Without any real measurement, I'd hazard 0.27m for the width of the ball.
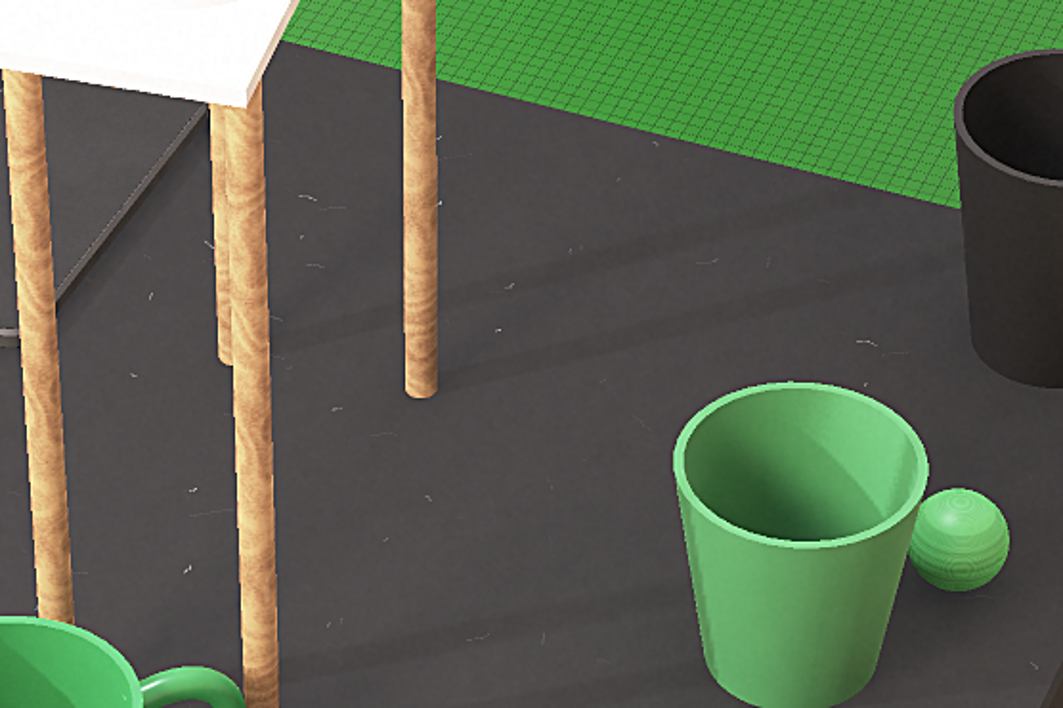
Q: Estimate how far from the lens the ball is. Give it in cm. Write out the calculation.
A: Real span ≈ 3.1 cm
Edges: (914, 528), (1006, 553)
Span in pixels = √((1006 - 914)² + (553 - 528)²) = 95 px
Focal length ≈ 5270 px
Depth = focal length · real span / span in pixels = 5270 · 3.1 / 95 = 172.0 cm
